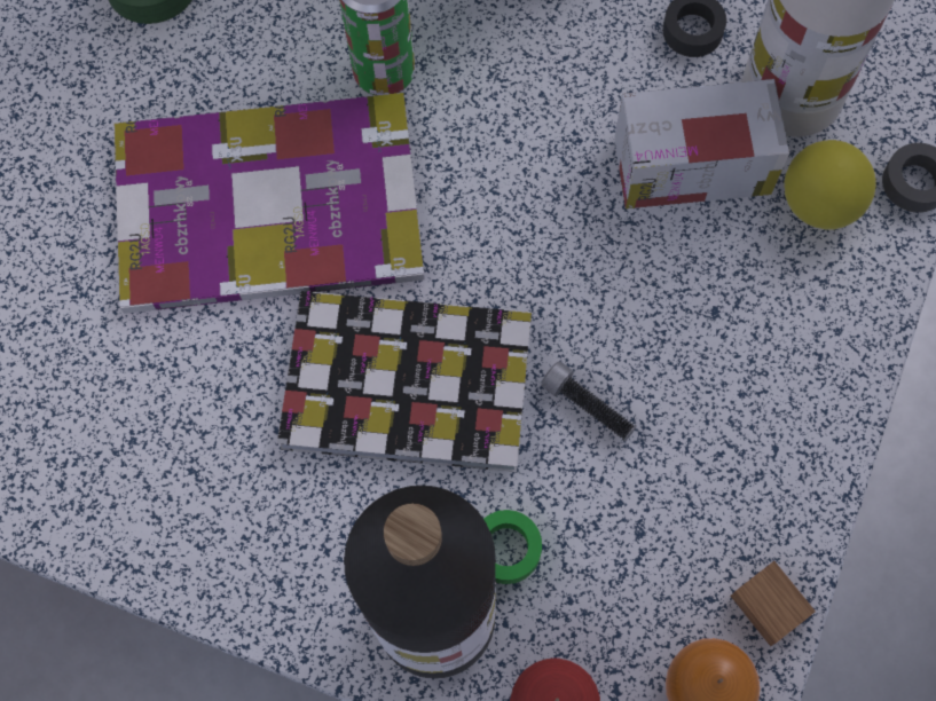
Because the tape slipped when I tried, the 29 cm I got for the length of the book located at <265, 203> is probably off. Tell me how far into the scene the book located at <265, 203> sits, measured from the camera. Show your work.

Actual size ≈ 24.1 cm
Edges: (117, 218), (414, 185)
Apparent size = √((414 - 117)² + (218 - 185)²) = 299 px
Focal length ≈ 1370 px
Depth = focal length × actual size / apparent size = 1370 × 24.1 / 299 = 110.4 cm
